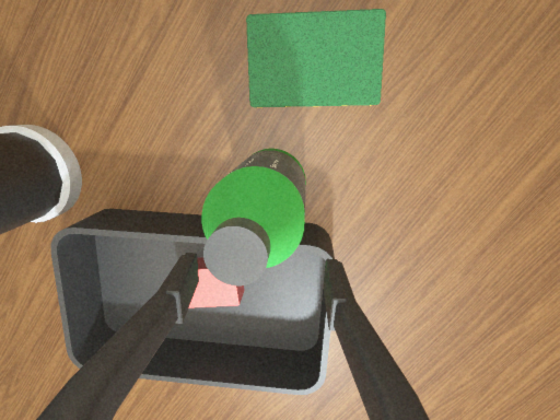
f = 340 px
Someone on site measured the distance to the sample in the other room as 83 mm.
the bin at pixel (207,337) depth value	365 mm.
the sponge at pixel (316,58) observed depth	244 mm.
